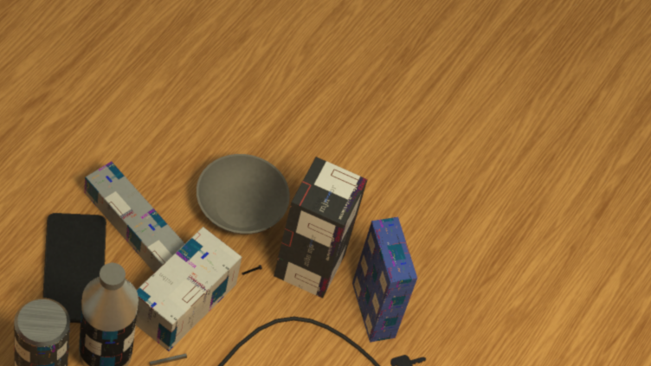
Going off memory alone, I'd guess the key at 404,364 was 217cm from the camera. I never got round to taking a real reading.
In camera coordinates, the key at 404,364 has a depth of 241cm.
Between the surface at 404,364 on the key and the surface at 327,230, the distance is 22cm.
